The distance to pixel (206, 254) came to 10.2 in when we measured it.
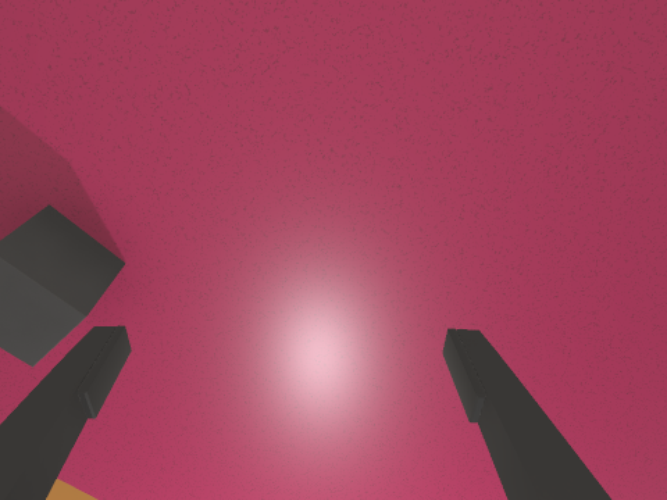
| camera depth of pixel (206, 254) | 10.2 in |
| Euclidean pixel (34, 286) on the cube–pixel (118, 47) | 4.9 in |
